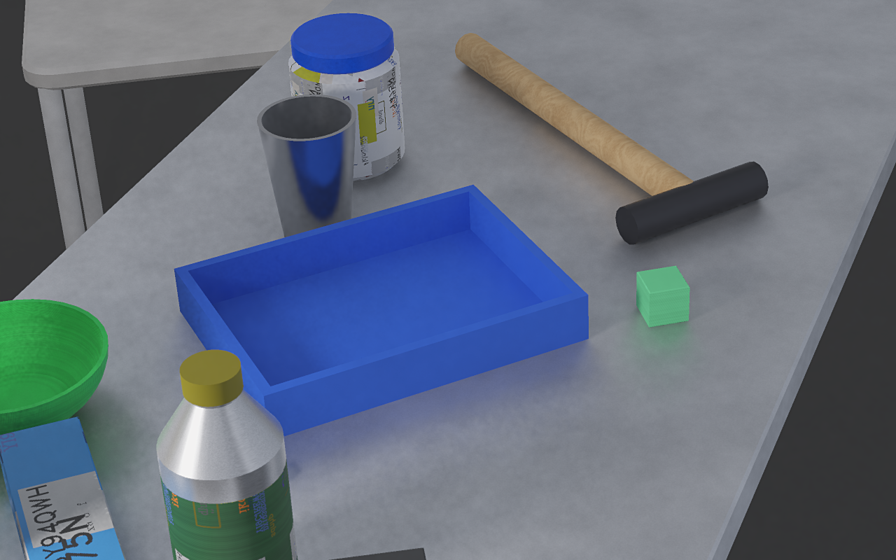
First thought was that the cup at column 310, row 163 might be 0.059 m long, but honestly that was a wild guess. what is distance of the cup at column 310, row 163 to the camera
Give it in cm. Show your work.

True span ≈ 9.1 cm
Endpoints: (301, 95), (332, 223)
Span in the image = sqrt((332 - 301)^2 + (223 - 95)^2) = 132 px
Focal length ≈ 1900 px
Depth = focal length * true span / span in the image = 1900 * 9.1 / 132 = 131.0 cm
